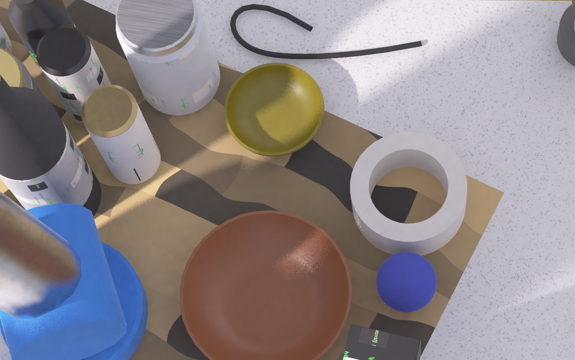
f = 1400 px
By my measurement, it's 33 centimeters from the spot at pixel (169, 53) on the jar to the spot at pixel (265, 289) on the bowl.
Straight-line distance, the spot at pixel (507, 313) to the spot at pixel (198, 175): 45 centimeters.
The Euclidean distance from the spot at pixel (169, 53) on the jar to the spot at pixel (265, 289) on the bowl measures 33 centimeters.
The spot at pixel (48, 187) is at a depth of 172 centimeters.
